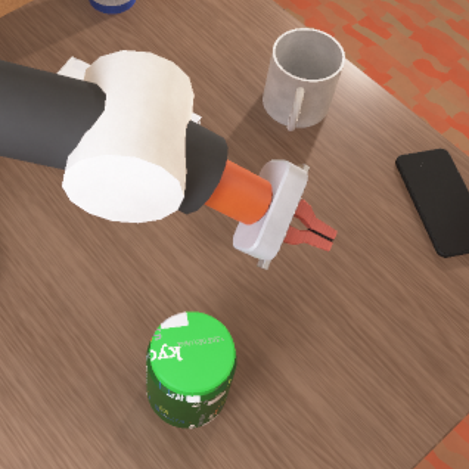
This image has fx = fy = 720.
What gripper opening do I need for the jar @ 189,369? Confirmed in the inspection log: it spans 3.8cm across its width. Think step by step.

Actual span ≈ 3.8 cm (your figure)
Answer: 3.8 cm
